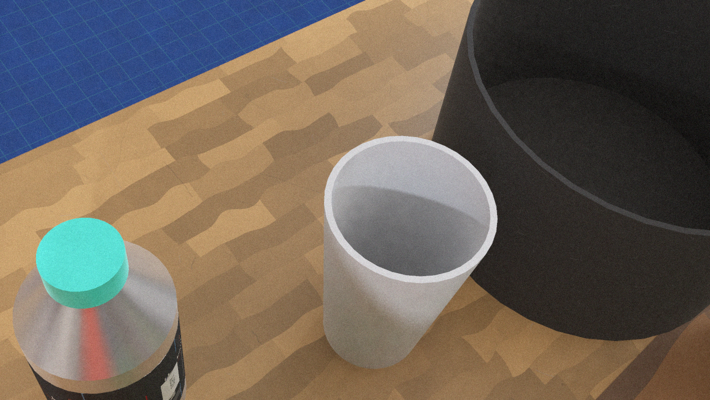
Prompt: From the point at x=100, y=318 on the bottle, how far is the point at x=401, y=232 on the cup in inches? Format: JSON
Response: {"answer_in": 6.4}

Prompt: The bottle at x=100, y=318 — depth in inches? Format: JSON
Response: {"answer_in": 11.4}

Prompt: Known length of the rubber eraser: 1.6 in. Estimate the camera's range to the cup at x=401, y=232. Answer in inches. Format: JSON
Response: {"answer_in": 15.9}

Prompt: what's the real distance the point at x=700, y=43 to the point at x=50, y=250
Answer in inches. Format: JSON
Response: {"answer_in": 15.5}

